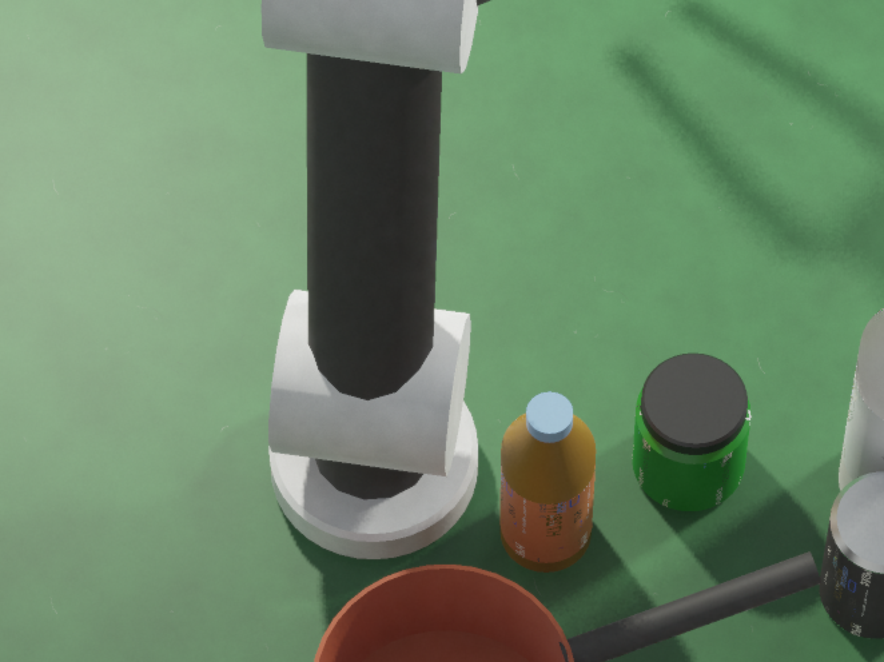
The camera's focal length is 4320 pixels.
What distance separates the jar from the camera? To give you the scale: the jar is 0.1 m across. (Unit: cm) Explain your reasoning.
True size ≈ 10.0 cm, as given
Endpoints: (635, 426), (748, 437)
Size in pixels = √((748 − 635)² + (437 − 426)²) = 114 px
Distance = focal length × true size / size in pixels = 4320 × 10.0 / 114 = 378.9 cm
